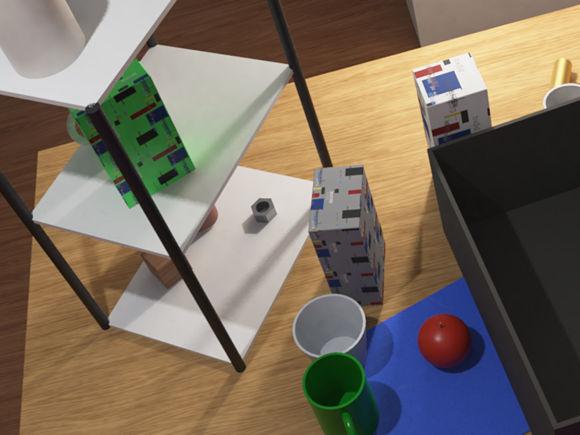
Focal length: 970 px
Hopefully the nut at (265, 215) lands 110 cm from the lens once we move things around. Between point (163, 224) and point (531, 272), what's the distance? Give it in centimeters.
50 cm
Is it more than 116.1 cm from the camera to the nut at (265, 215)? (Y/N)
Y
